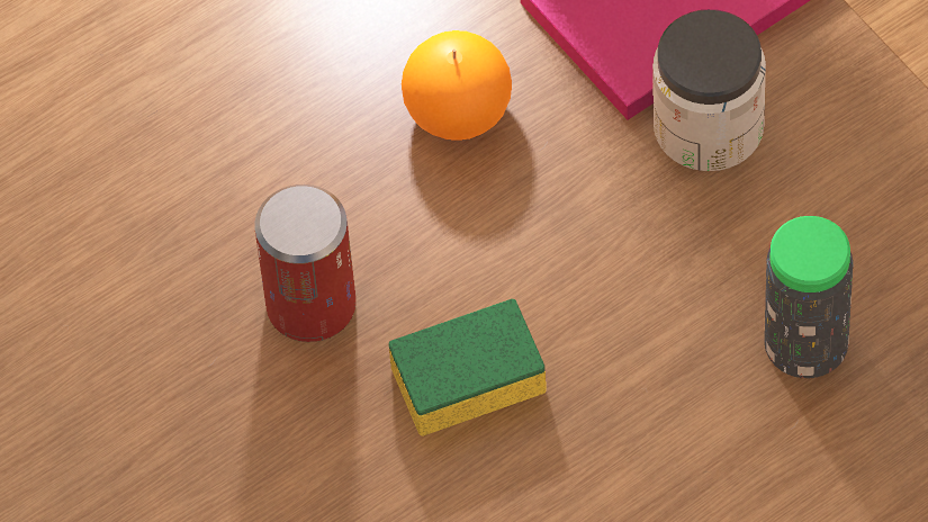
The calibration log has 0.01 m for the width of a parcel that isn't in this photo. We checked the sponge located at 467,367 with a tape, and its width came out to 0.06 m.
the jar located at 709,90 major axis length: 0.1 m
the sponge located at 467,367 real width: 0.06 m
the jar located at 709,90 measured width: 0.07 m
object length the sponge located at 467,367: 0.09 m
